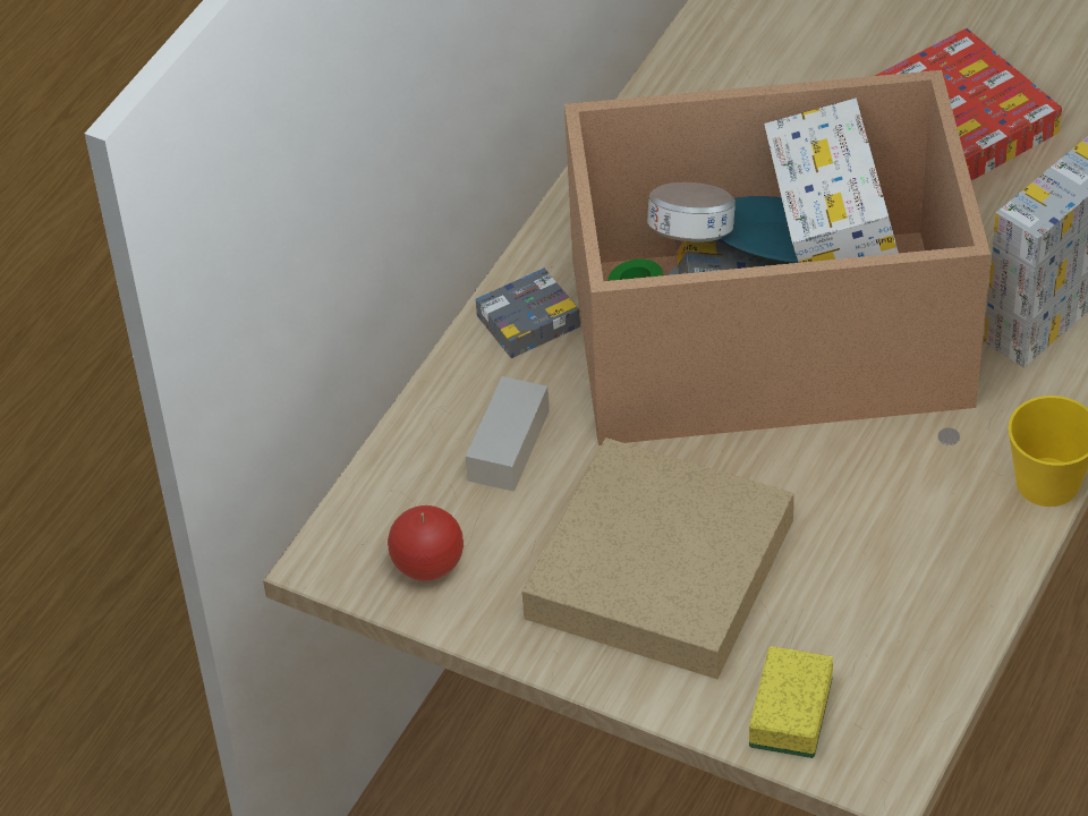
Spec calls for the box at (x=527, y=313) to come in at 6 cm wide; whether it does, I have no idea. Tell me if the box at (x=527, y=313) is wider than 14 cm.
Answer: No
